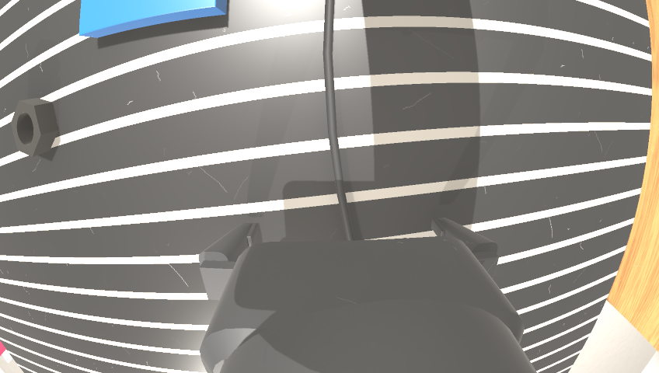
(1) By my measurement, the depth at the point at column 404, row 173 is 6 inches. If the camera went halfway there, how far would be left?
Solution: 3 inches
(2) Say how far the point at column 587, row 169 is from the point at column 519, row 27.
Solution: About 4.3 inches
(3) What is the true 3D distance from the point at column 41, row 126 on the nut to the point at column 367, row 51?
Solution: About 7.5 inches
